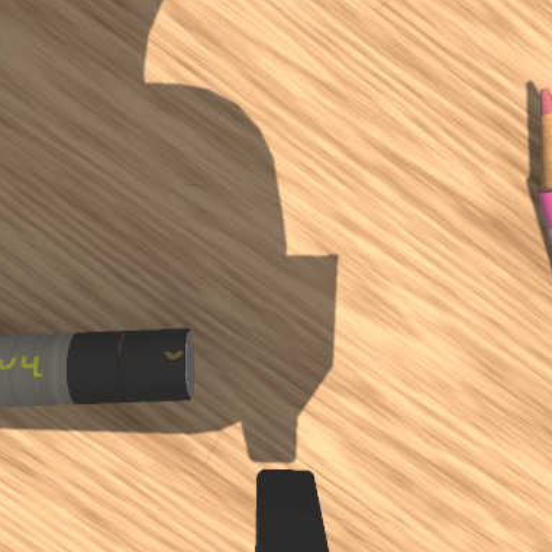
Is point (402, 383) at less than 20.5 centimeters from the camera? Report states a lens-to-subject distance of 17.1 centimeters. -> yes
